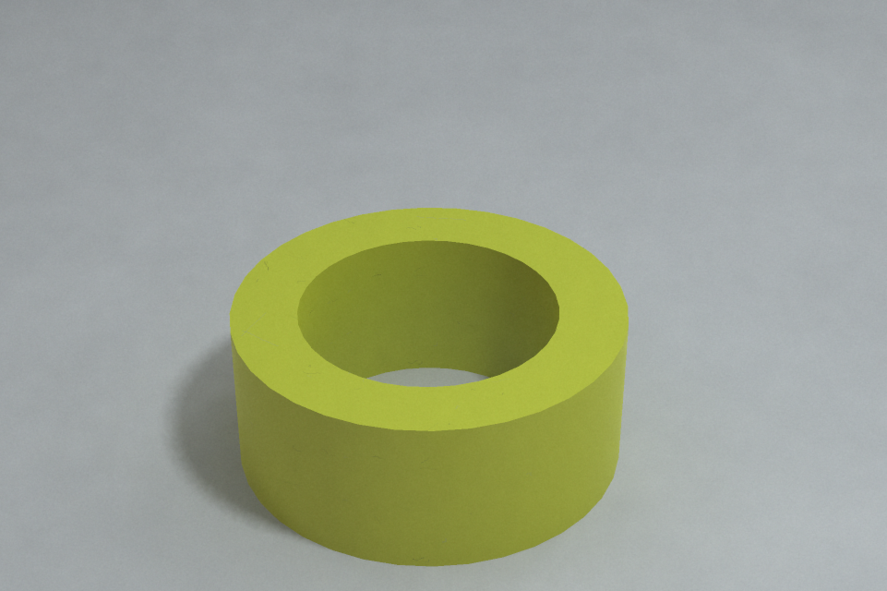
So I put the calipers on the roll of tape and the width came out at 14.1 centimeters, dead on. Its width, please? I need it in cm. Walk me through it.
Real size ≈ 14.1 cm (as stated)
So the width is 14.1 cm.
